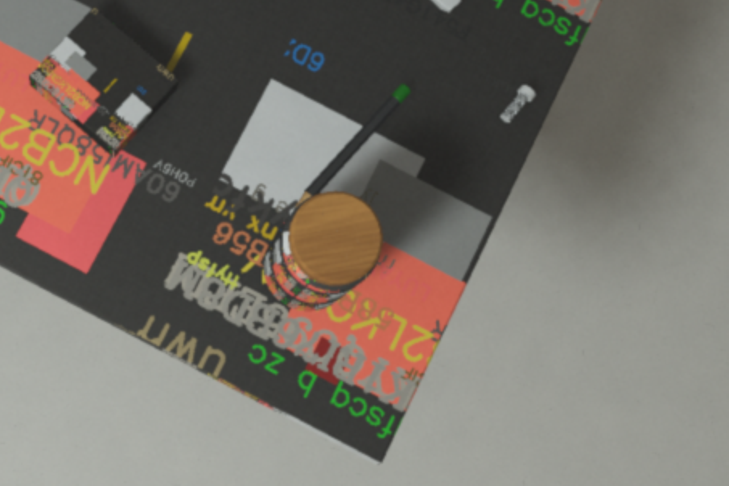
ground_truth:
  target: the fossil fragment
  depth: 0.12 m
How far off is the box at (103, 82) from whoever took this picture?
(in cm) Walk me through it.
True span: about 8.3 cm
Edge pixels: (60, 44), (148, 120)
Span in pixels = sqrt((148 - 60)^2 + (120 - 44)^2) = 116 px
Focal length: about 1560 px
Depth = focal length * true span / span in pixels = 1560 * 8.3 / 116 = 111.6 cm
